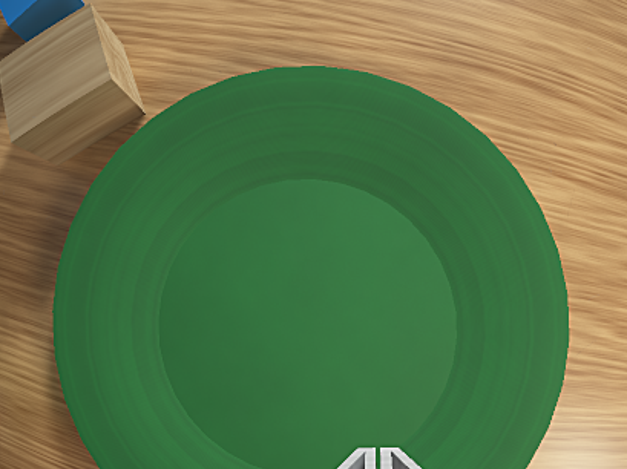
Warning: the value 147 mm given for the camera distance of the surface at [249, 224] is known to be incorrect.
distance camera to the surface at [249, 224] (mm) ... 236
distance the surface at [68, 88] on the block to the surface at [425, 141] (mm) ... 180
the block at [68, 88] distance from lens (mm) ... 204
